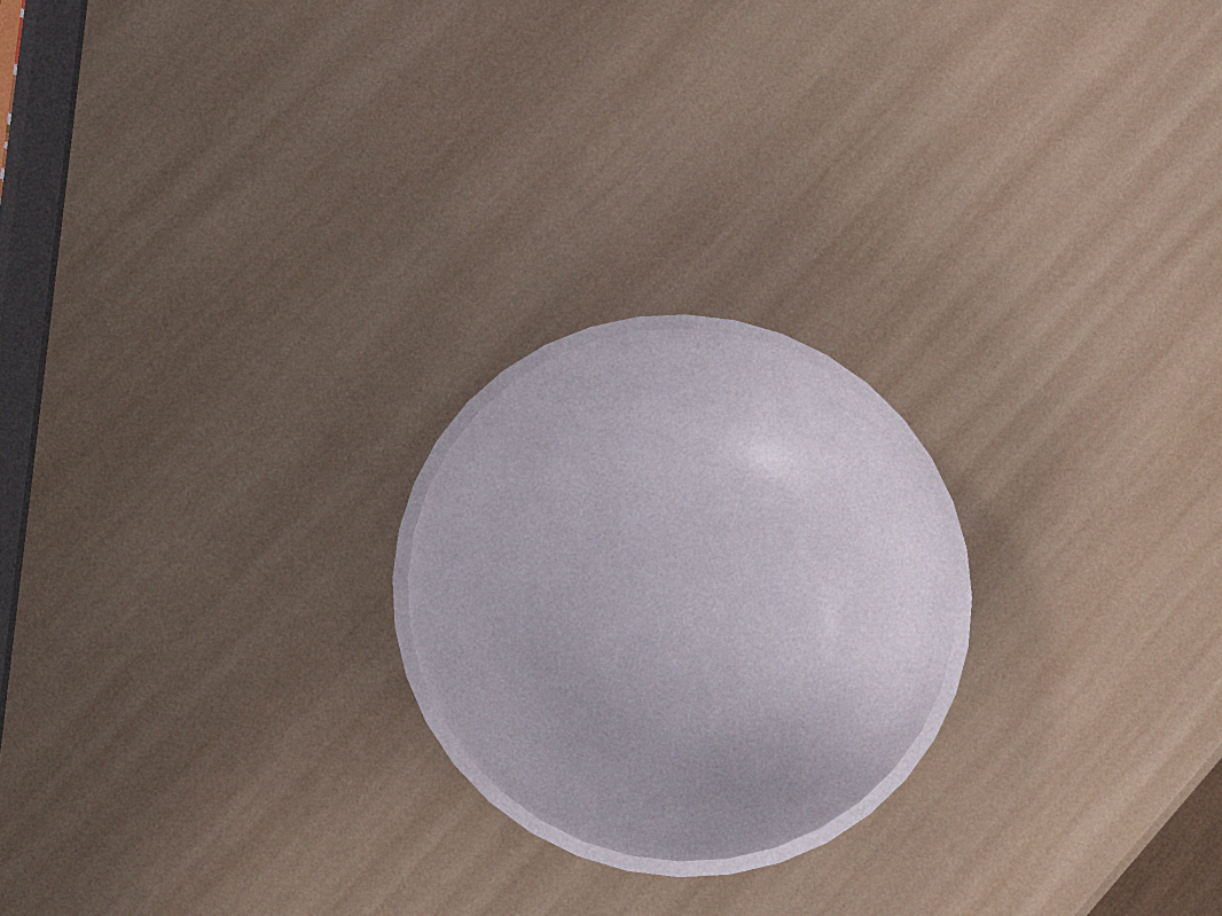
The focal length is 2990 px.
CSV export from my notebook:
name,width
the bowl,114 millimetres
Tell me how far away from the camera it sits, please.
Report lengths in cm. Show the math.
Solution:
Physical span = 11.4 cm (your figure)
Opposite edges: (405, 512), (958, 678)
Span in pixels = √((958 − 405)² + (678 − 512)²) = 577 px
Depth = focal length × physical span ÷ span in pixels = 2990 × 11.4 ÷ 577 = 59.1 cm
